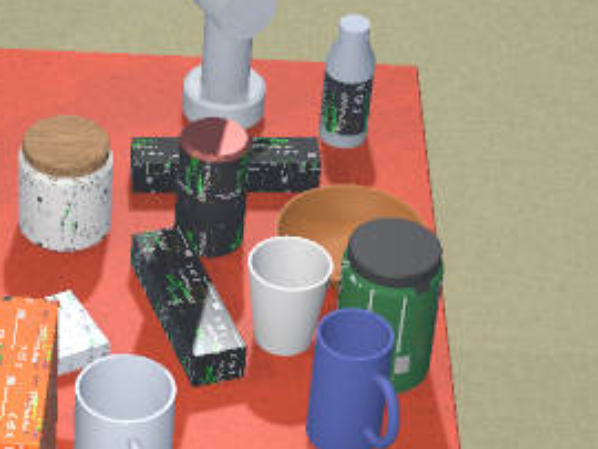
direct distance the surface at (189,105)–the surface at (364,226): 0.38 m
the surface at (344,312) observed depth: 2.1 m
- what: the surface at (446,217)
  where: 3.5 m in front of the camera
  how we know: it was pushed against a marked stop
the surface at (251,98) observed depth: 2.51 m
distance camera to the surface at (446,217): 3.5 m
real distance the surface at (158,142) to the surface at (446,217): 1.12 m
